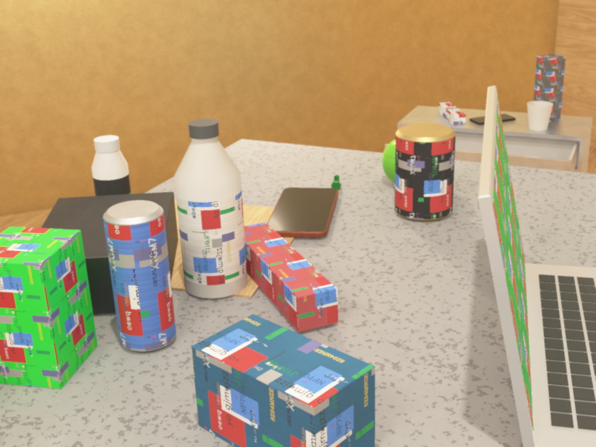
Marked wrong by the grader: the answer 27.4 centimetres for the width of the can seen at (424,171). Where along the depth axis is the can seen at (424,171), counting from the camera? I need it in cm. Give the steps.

True size ≈ 7.2 cm
Edges: (395, 172), (453, 172)
Apparent size = 453 - 395 = 58 px
Focal length ≈ 810 px
Distance = focal length * true size / apparent size = 810 * 7.2 / 58 = 100.6 cm
